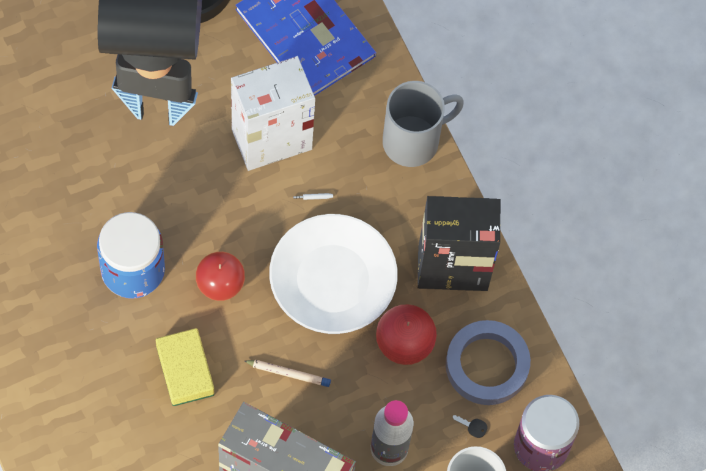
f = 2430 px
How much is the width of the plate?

Roughly 0.17 m.

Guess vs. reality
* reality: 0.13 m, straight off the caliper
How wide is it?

According to the information above, 0.13 m.

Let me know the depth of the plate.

2.5 m from the camera.

